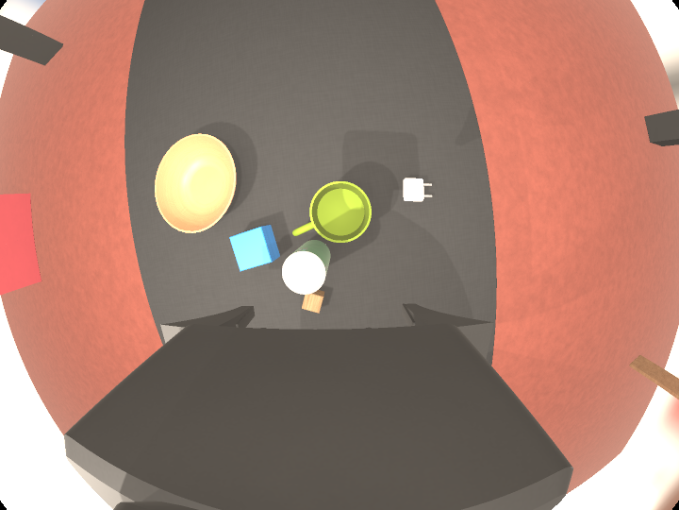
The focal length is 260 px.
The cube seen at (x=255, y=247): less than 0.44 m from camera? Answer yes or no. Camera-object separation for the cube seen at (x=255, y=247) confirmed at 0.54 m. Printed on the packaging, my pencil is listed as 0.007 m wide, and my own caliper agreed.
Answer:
no
